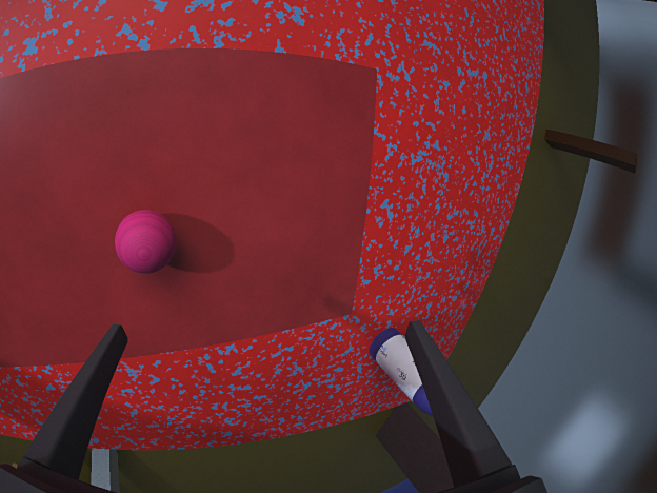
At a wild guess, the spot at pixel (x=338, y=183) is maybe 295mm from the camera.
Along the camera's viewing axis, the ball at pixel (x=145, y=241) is 142mm out.
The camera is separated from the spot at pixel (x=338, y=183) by 234mm.
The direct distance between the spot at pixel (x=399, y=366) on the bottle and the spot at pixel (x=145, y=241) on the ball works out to 271mm.
